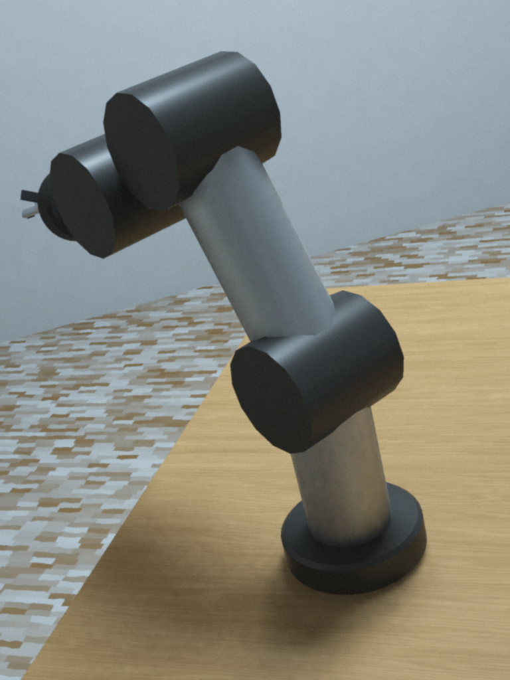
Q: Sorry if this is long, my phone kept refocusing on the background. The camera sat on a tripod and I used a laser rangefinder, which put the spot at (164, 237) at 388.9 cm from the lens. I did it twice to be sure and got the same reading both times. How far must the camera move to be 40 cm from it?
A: 348.9 cm
